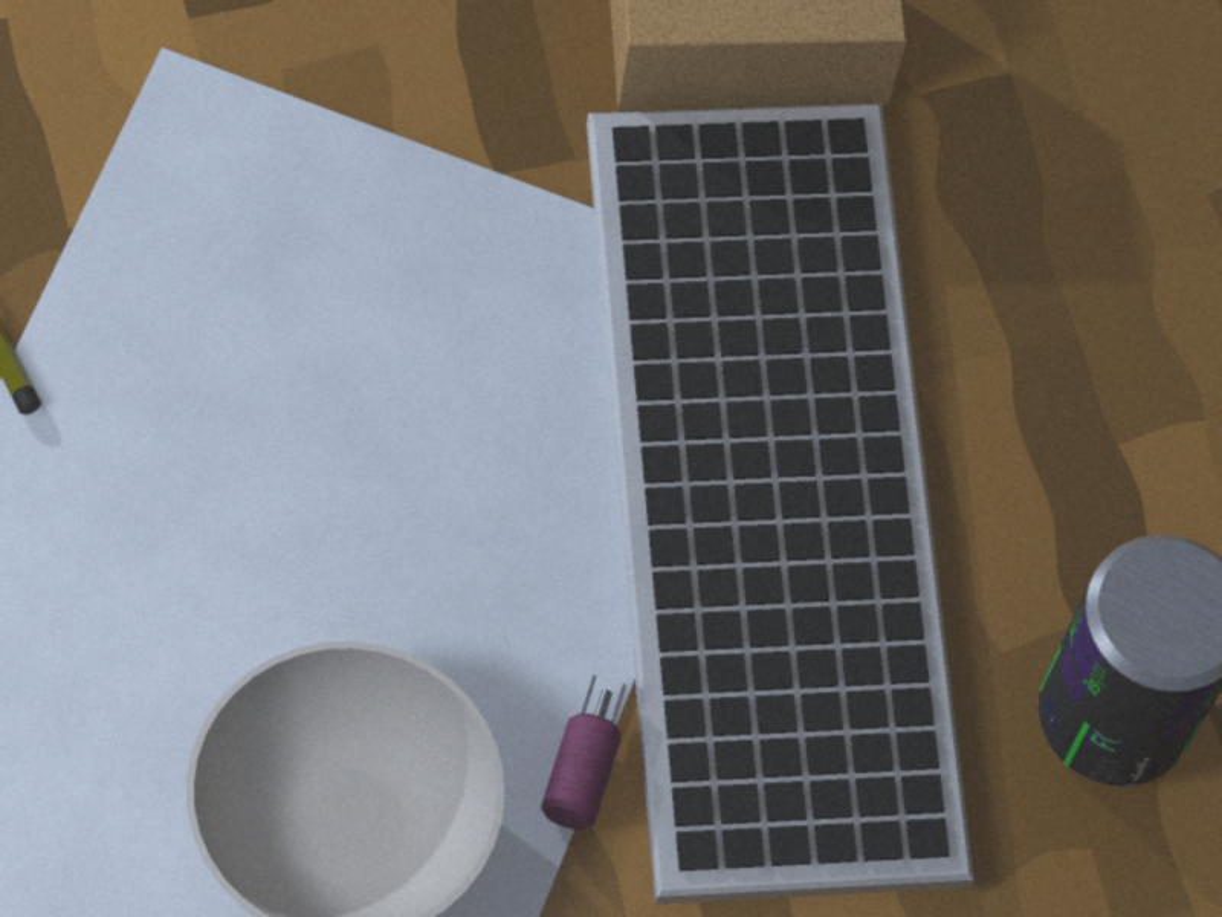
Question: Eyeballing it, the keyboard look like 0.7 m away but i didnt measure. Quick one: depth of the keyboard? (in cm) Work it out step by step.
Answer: True size ≈ 13.1 cm
Opposite edges: (620, 514), (926, 487)
Apparent size = √((926 − 620)² + (514 − 487)²) = 307 px
Focal length ≈ 4330 px
Depth = focal length × true size / apparent size = 4330 × 13.1 / 307 = 184.8 cm
